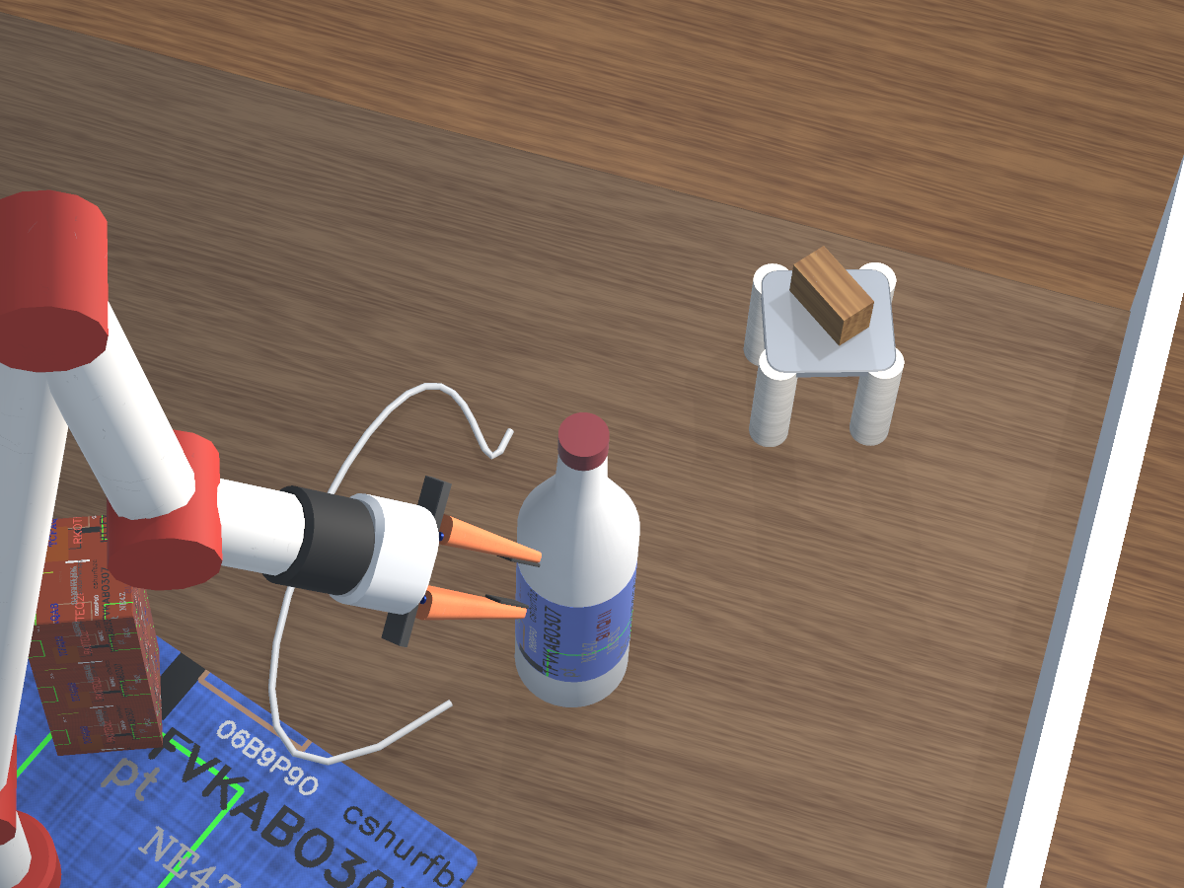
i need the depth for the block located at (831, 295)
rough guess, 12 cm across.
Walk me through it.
True size ≈ 3.7 cm
Edge pixels: (811, 313), (851, 277)
Apparent size = √((851 - 811)² + (313 - 277)²) = 54 px
Focal length ≈ 3080 px
Depth = focal length × true size / apparent size = 3080 × 3.7 / 54 = 211.0 cm
